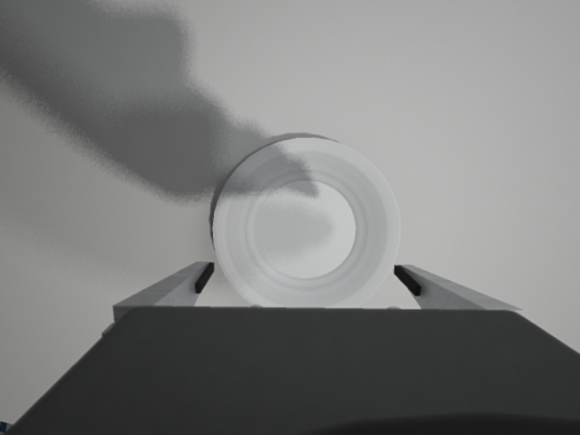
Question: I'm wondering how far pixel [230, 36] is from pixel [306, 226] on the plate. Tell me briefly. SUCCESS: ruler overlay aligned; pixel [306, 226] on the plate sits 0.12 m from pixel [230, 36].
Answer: It comes to 0.12 m.

